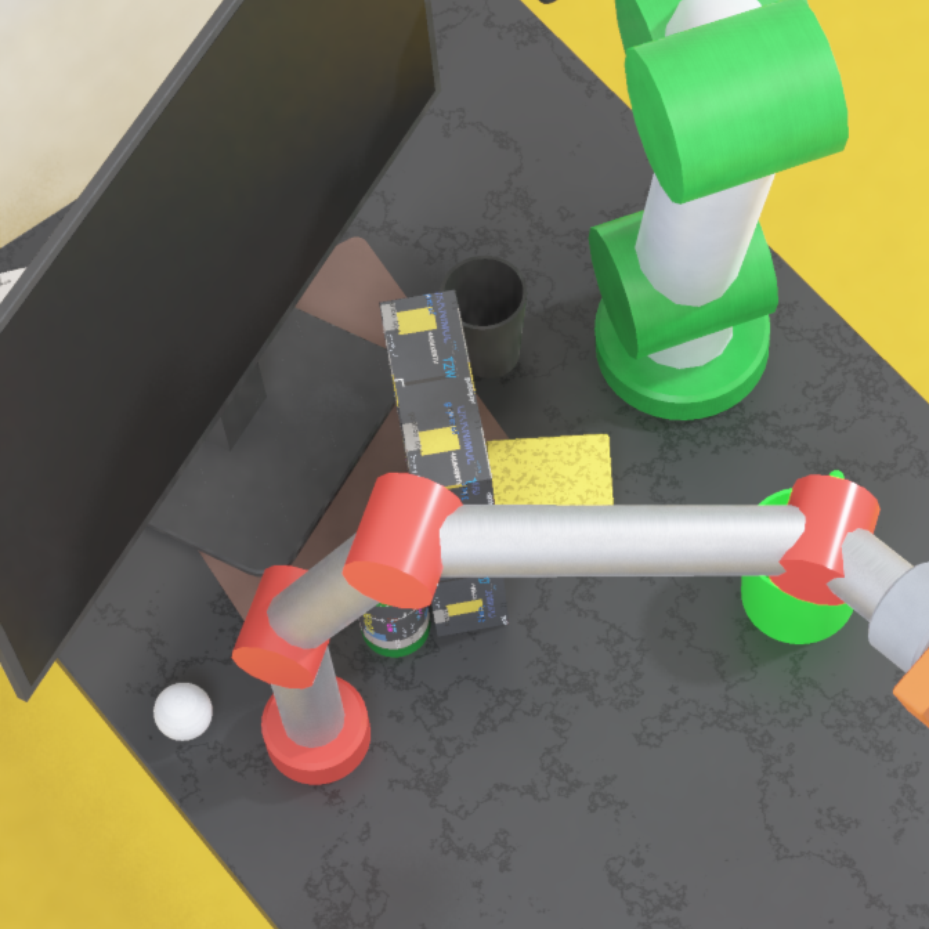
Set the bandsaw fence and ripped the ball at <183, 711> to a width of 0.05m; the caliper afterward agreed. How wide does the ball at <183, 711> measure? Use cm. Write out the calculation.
Physical size = 5.0 cm (from the question)
So the width is 5.0 cm.
